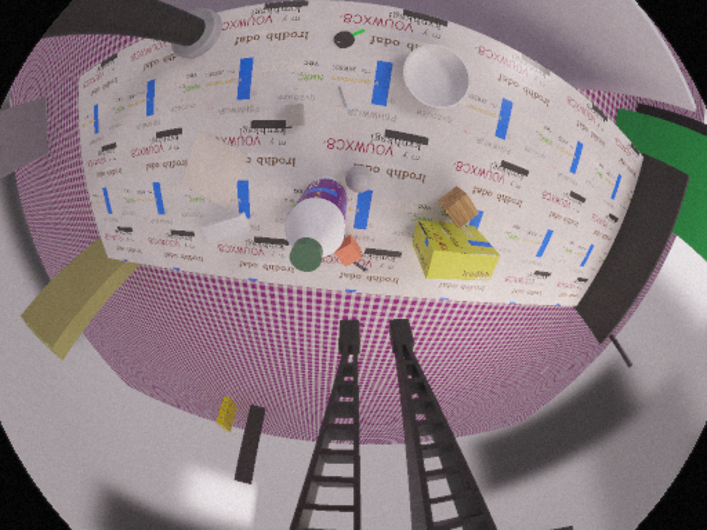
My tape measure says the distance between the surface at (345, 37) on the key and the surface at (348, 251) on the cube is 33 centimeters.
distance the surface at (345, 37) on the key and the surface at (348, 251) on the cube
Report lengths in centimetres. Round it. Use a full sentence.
The straight-line distance between the surface at (345, 37) on the key and the surface at (348, 251) on the cube is 33 centimeters.
